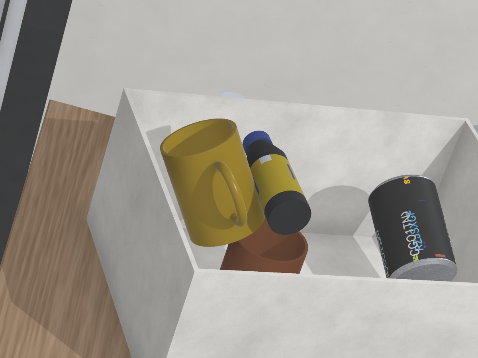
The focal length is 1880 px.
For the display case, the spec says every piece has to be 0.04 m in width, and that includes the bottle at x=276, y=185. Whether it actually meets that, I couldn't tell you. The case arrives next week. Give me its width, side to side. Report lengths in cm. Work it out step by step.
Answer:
Distance: about 189.3 cm
Opposite edges: (255, 190), (294, 173)
Apparent span = sqrt((294 - 255)^2 + (190 - 173)^2) = 43 px
Real span = distance * apparent span / focal length = 189.3 * 43 / 1880 = 4.3 cm
